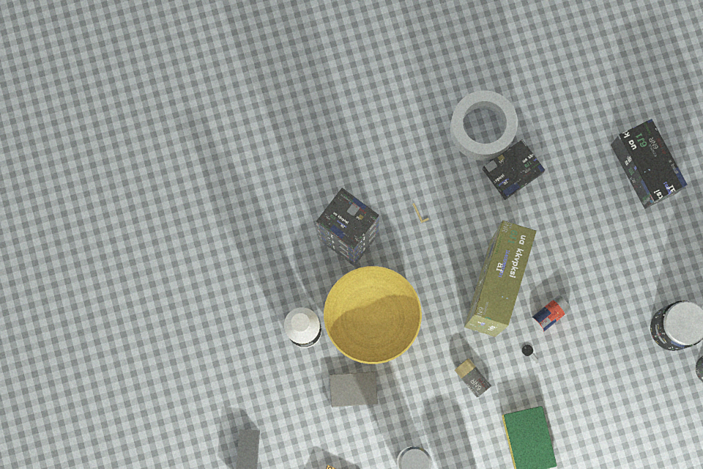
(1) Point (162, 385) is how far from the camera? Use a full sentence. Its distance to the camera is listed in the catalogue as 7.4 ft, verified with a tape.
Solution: Along the camera's viewing axis, point (162, 385) is 7.4 ft out.
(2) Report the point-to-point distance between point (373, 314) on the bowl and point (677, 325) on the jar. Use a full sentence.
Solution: The segment joining point (373, 314) on the bowl and point (677, 325) on the jar has a length of 1.7 ft.
